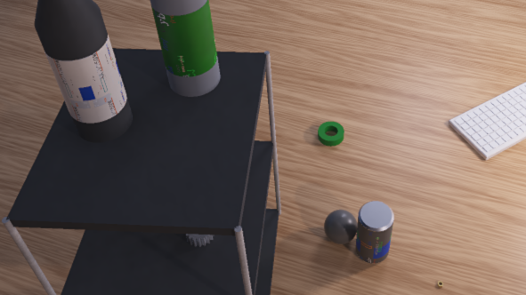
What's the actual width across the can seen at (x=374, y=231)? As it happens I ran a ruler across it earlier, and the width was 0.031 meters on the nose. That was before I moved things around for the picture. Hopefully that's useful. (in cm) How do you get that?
Actual size = 3.1 cm (from the question)
There's nothing to calculate: the width is 3.1 cm.
